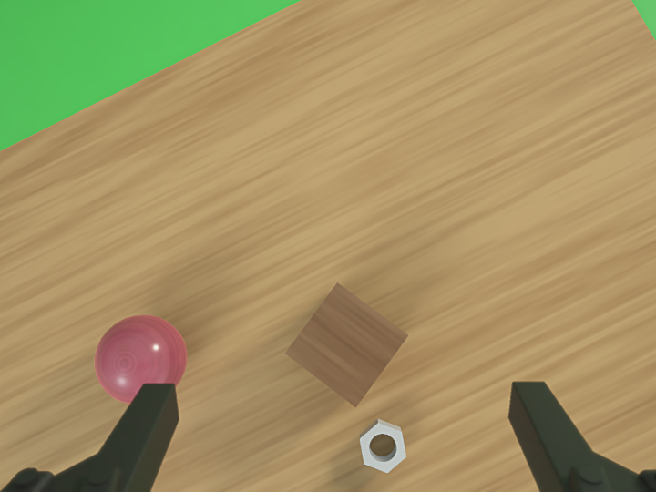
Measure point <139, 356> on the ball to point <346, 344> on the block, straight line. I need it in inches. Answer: ~3.4 inches
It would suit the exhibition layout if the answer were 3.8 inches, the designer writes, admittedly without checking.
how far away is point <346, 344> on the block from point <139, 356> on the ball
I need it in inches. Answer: Somewhere around 3.4 inches.
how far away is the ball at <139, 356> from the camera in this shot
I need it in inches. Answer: 9.8 inches or so.
